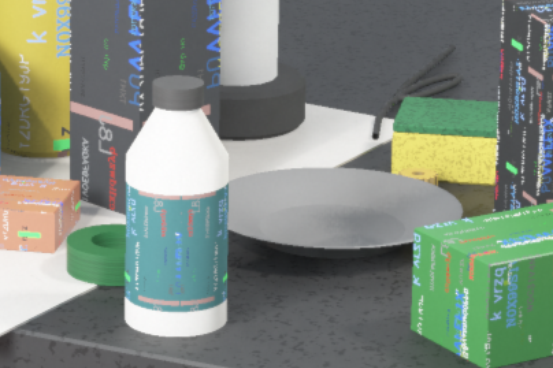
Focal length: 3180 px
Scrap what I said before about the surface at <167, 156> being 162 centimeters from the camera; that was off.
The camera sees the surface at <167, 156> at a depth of 182 centimeters.
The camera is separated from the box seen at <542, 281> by 181 centimeters.
